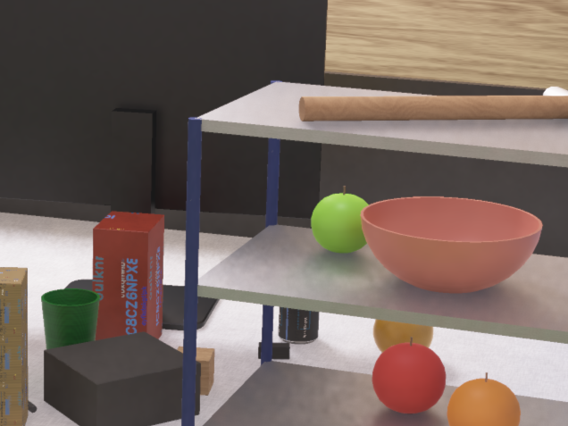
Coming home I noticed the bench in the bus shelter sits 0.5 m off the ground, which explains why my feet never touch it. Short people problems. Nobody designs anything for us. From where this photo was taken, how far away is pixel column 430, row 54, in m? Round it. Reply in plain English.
3.9 m or so.
